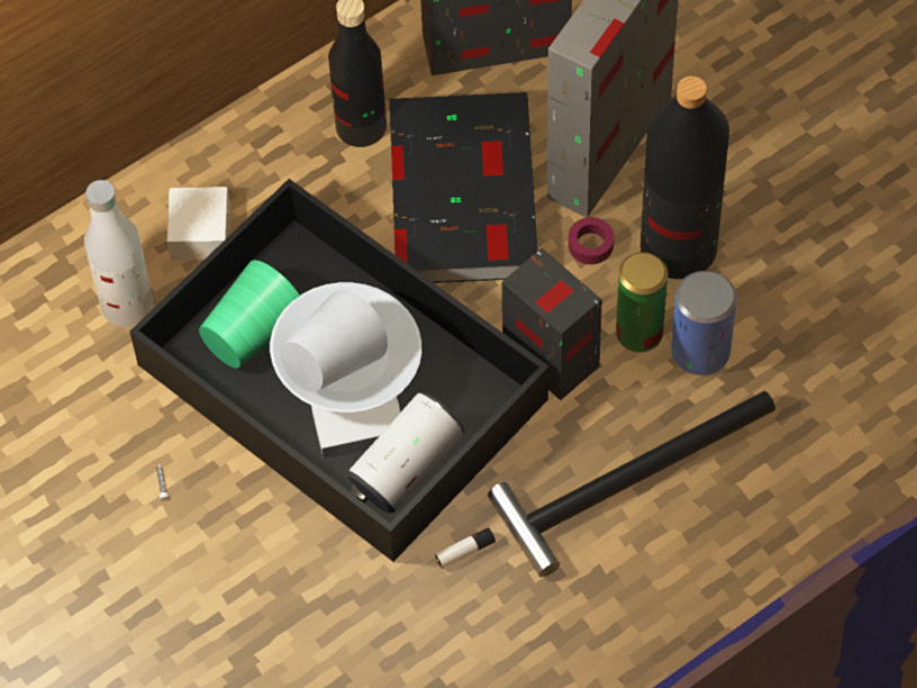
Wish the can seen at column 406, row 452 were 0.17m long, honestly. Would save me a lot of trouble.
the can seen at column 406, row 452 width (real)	0.06m.
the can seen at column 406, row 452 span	0.13m.
